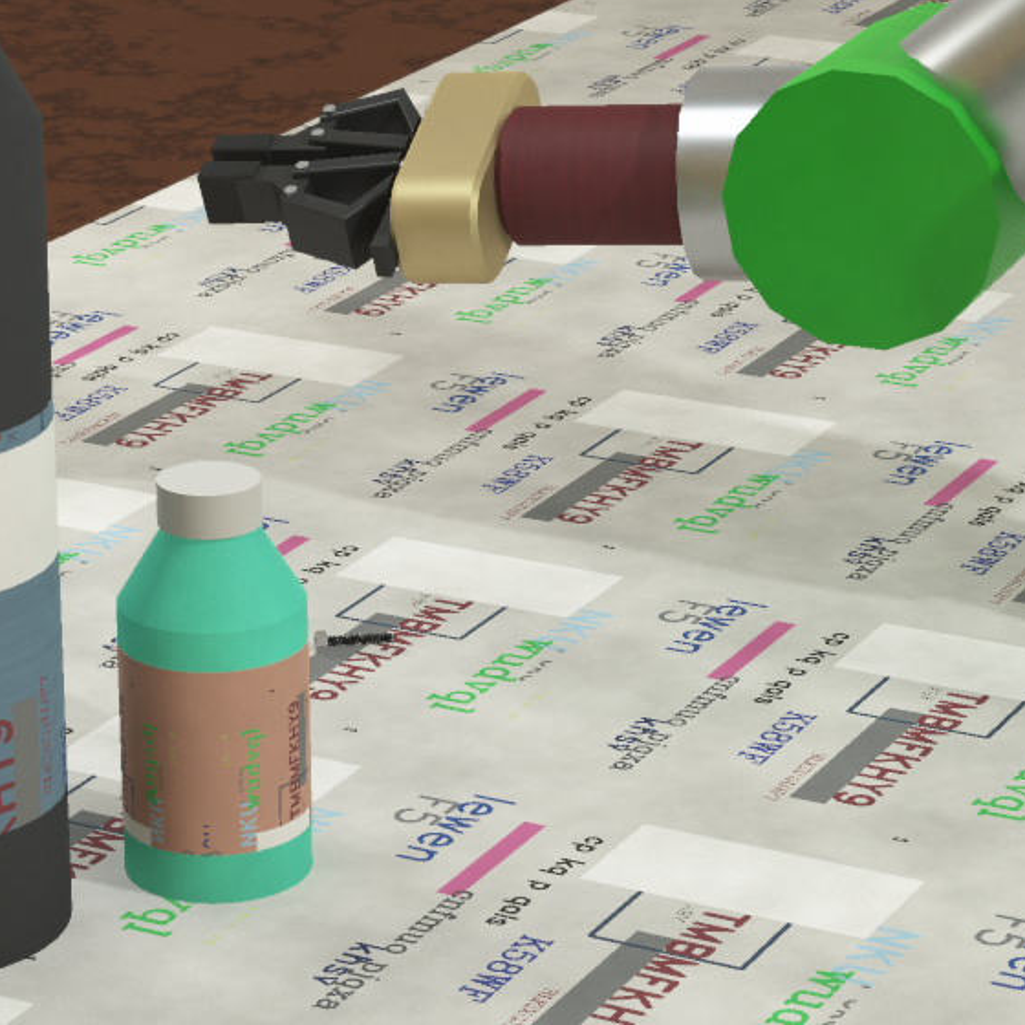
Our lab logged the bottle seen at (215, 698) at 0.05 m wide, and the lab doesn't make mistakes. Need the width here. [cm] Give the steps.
True size = 5.0 cm (your figure)
Answer: 5.0 cm
